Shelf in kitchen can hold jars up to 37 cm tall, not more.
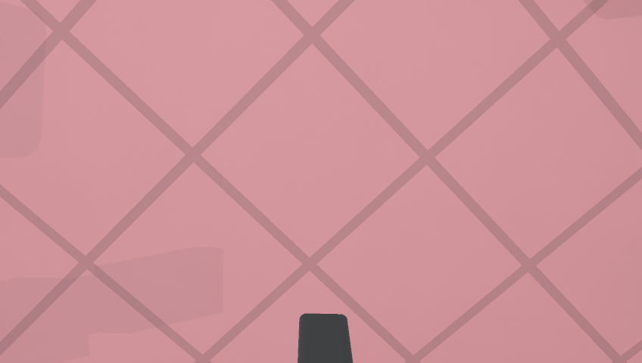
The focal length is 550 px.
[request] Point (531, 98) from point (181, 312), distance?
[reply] Taking depth into account, point (531, 98) and point (181, 312) are 12 cm apart.
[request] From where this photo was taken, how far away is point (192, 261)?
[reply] In camera coordinates, point (192, 261) has a depth of 16.3 cm.
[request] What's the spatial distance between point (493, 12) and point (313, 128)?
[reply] From point (493, 12) to point (313, 128) it is 5.7 cm.
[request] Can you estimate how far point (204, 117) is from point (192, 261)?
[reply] Taking depth into account, point (192, 261) and point (204, 117) are 4.3 cm apart.
